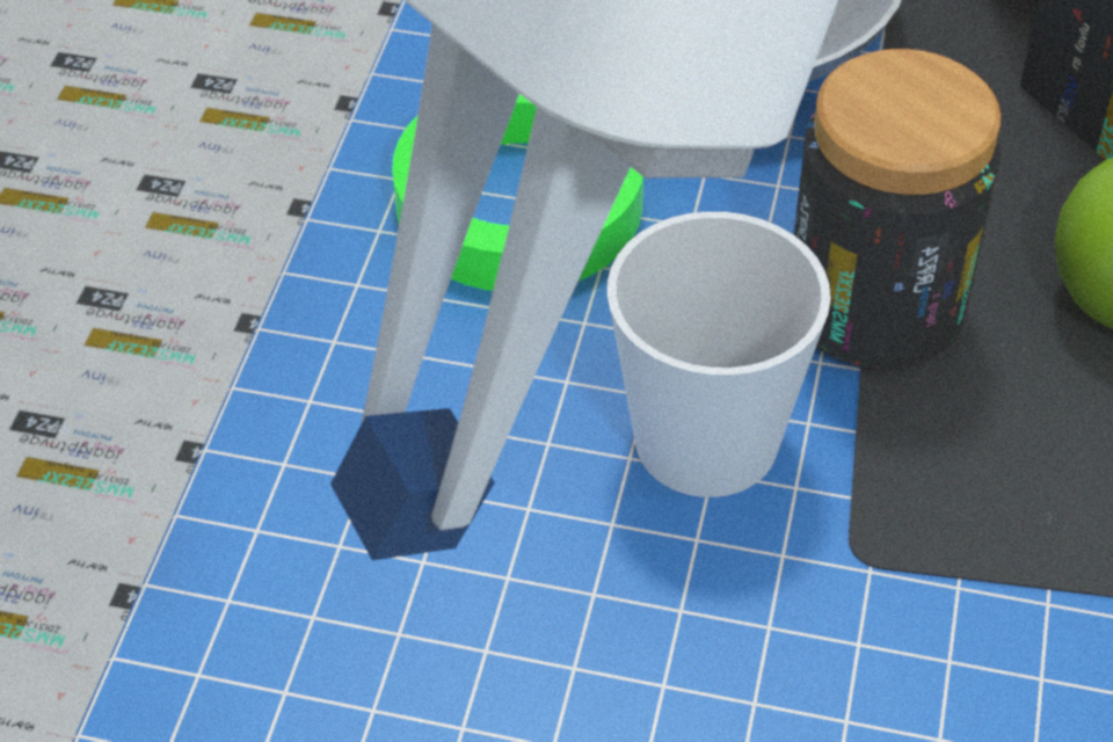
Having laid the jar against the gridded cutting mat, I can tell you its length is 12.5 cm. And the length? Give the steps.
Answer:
Real span = 12.5 cm (as stated)
Answer: 12.5 cm
